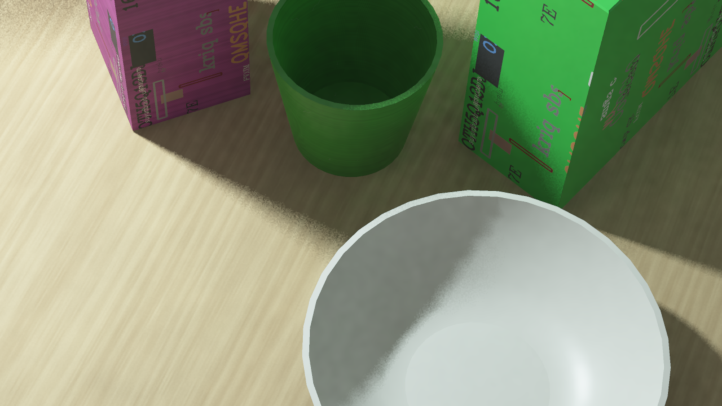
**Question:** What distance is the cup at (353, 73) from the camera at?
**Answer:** 901 mm

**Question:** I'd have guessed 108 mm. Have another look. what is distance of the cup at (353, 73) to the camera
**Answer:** 901 mm

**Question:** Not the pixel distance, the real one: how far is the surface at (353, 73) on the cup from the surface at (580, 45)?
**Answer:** 175 mm

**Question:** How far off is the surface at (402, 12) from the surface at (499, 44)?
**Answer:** 71 mm

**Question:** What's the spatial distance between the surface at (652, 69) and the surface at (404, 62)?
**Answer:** 126 mm

